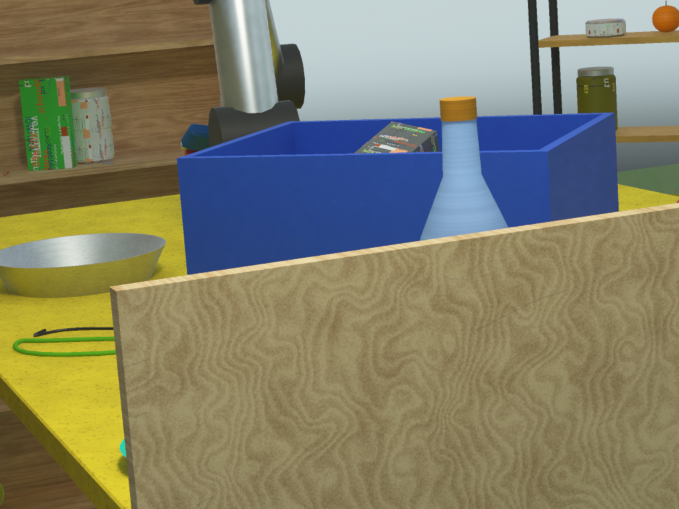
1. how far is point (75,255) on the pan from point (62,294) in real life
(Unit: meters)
0.2 metres
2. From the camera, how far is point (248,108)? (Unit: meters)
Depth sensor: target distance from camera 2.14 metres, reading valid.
2.14 metres
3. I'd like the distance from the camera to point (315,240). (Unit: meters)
1.74 metres
